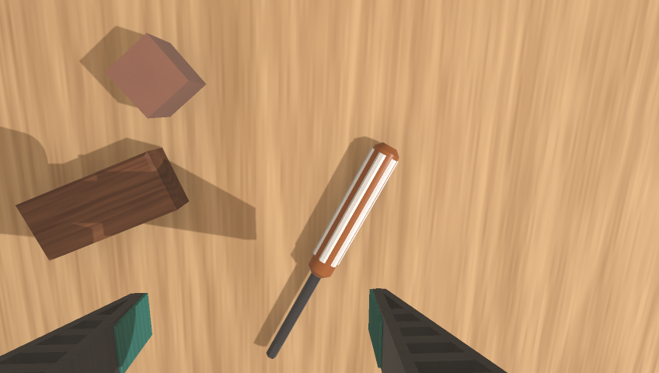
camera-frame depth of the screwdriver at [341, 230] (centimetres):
18.7
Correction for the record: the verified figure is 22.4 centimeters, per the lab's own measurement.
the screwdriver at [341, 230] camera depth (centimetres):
22.4
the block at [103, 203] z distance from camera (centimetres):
21.1
